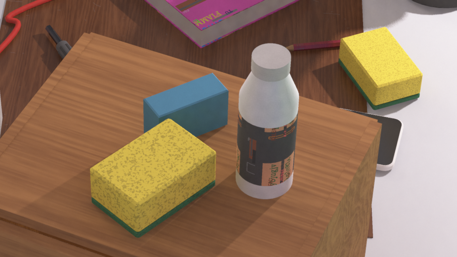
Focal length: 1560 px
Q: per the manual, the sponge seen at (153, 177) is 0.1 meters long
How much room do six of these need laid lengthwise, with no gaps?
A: Going by the figure you gave, it's 0.6 meters.
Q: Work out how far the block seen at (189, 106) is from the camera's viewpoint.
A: 1.32 meters from the camera.
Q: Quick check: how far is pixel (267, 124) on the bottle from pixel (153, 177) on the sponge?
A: 0.1 meters
